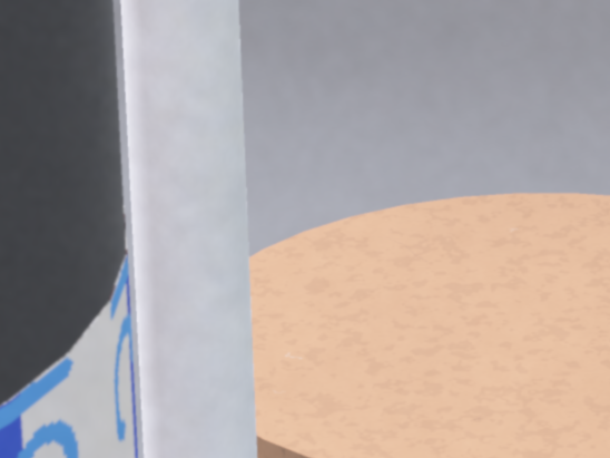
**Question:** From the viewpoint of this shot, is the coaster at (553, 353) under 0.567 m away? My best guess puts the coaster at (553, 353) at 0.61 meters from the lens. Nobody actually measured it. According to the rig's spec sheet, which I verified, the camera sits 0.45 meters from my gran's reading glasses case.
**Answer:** nope

